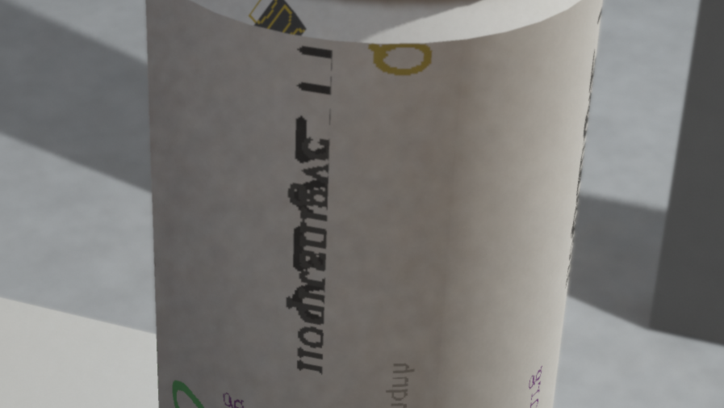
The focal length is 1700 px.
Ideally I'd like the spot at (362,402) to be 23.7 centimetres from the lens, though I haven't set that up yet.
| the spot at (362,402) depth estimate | 26.9 centimetres. |
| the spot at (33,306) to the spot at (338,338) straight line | 16.2 centimetres. |
